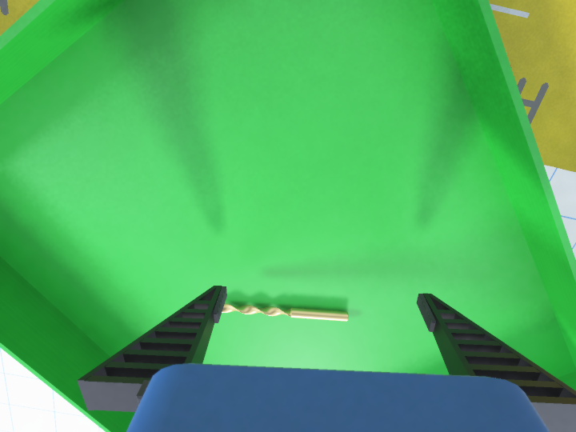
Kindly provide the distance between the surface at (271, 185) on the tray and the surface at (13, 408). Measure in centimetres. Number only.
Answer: 21.1
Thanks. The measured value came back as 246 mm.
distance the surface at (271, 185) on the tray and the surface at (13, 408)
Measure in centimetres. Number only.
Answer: 24.6
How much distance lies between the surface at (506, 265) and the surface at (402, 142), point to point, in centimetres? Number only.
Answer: 8.9
